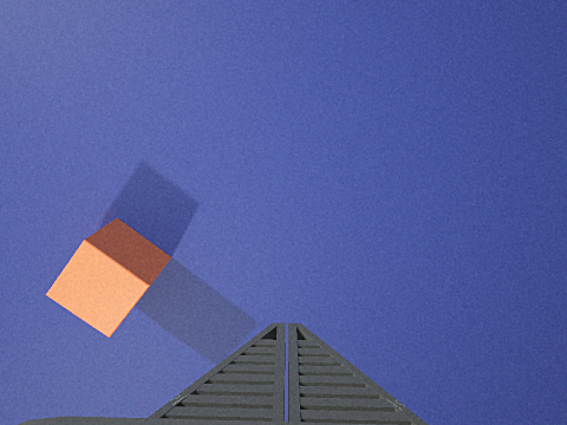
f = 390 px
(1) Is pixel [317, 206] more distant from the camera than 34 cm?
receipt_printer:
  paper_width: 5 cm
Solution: Nope
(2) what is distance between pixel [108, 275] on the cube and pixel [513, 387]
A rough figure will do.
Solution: A straight line from pixel [108, 275] on the cube to pixel [513, 387] would be 32 cm long.
